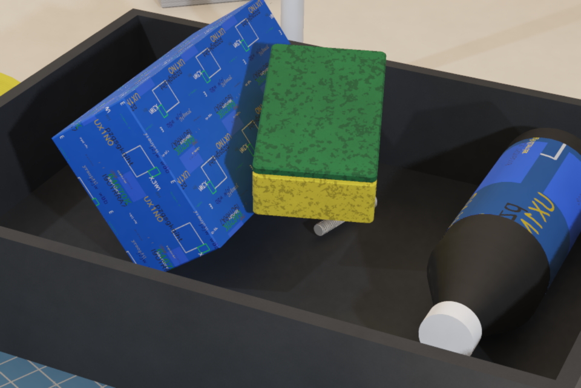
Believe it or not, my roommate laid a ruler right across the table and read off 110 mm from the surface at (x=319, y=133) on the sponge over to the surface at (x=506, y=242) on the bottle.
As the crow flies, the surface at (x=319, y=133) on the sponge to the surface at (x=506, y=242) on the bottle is 110 mm.
